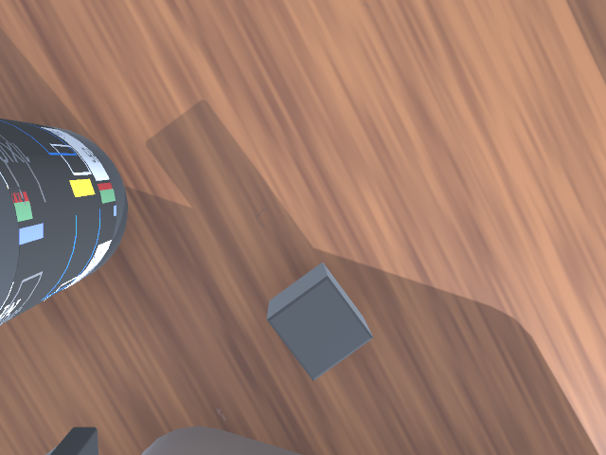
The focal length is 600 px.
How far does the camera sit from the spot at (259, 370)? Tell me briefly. Estimated at 230mm.
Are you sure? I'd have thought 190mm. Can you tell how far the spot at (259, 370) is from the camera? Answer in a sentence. The depth is 230mm.
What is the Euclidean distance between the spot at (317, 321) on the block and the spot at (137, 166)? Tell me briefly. Roughly 88mm.
